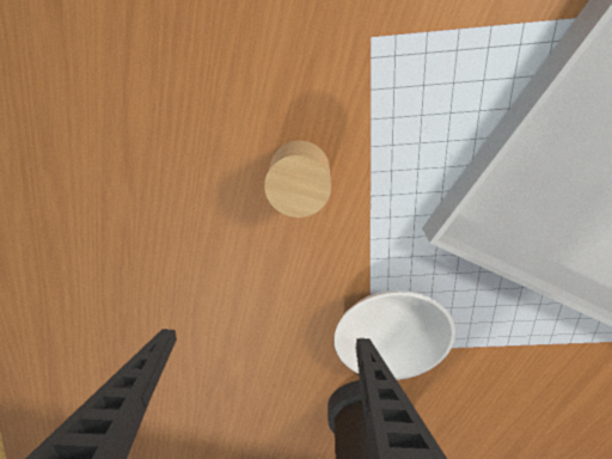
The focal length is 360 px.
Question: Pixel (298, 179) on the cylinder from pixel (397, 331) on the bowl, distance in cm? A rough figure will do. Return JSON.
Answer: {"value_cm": 19}

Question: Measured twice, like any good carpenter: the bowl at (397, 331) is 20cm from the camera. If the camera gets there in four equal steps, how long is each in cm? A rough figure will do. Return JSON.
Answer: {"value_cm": 5}

